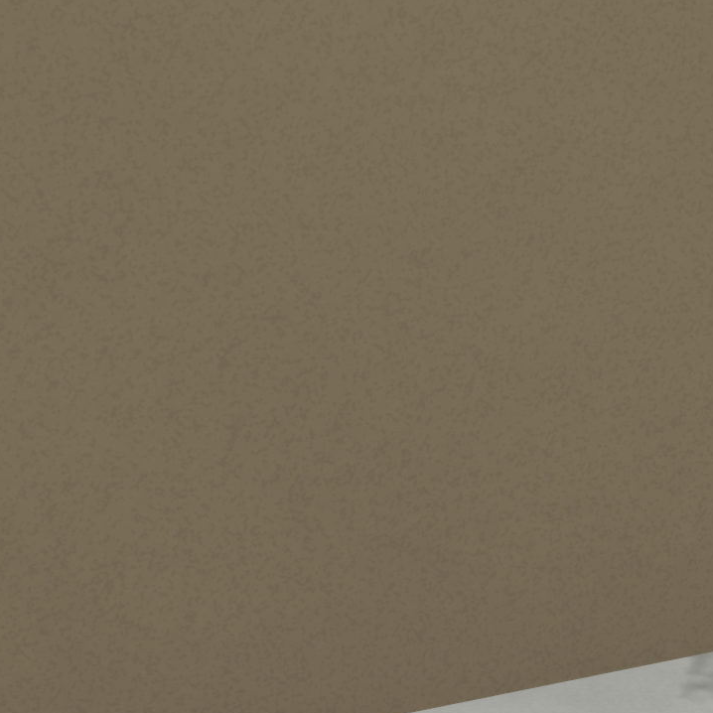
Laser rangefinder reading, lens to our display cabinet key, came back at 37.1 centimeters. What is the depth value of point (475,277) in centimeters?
about 34.2 cm
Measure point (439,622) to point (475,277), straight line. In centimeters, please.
about 5.9 cm
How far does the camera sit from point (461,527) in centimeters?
about 35.8 cm
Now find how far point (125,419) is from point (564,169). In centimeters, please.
about 7.6 cm
